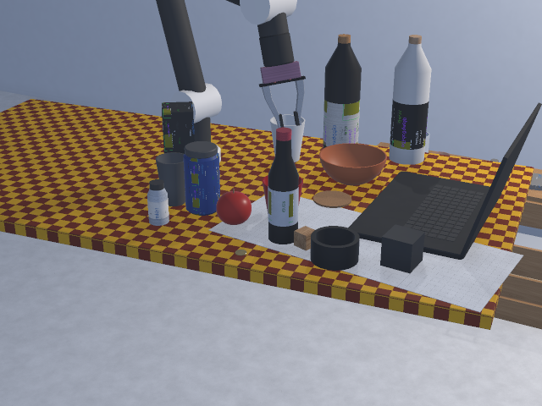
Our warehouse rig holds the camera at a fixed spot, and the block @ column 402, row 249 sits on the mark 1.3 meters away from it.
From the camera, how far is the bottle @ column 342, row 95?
The depth is 1.68 meters.
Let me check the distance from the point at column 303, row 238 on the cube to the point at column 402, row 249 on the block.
It comes to 0.17 meters.
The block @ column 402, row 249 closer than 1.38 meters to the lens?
Yes
